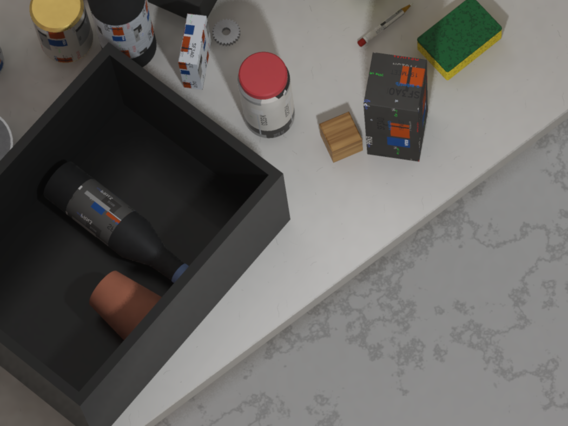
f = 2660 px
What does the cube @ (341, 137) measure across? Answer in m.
About 0.05 m
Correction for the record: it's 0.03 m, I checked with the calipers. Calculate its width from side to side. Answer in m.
0.03 m
